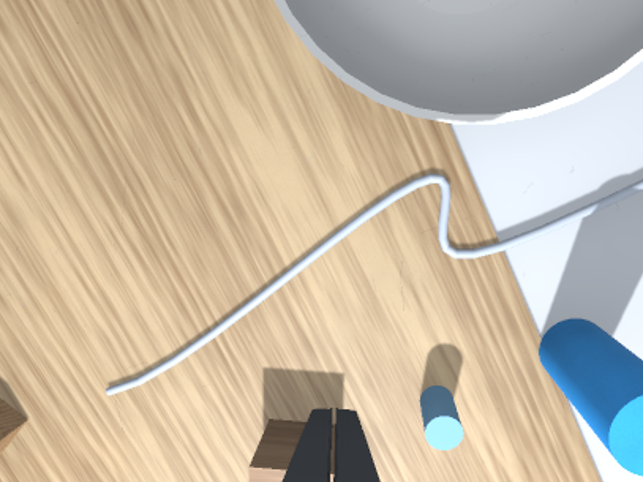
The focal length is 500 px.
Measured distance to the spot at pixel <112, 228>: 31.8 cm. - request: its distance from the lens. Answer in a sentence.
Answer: The spot at pixel <112, 228> has a depth from the camera of 31.8 cm.
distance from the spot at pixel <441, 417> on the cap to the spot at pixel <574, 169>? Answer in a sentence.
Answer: A string stretched from the spot at pixel <441, 417> on the cap to the spot at pixel <574, 169> would measure 16 cm.
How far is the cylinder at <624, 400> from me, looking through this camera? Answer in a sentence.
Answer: Measured from the camera, the cylinder at <624, 400> is 20.3 cm away.
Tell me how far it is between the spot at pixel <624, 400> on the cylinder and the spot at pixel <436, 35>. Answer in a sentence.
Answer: The distance from the spot at pixel <624, 400> on the cylinder to the spot at pixel <436, 35> is 20.1 cm.
